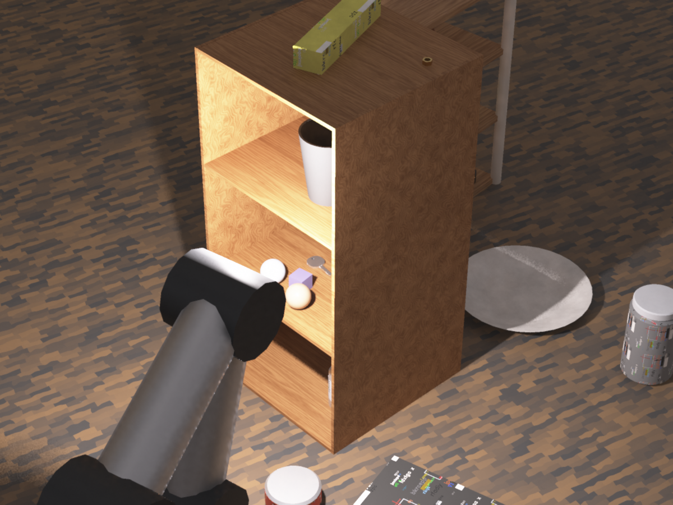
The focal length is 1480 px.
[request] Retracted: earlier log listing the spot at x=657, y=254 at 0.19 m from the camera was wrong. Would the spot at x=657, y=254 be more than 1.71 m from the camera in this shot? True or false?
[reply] True.
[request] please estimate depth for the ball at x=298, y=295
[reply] 2.24 m.
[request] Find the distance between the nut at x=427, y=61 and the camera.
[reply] 2.07 m.
